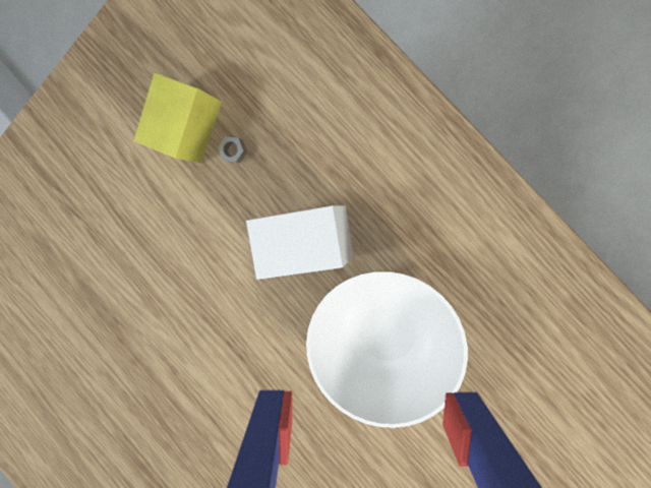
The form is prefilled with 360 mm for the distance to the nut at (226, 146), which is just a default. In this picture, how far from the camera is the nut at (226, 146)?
466 mm

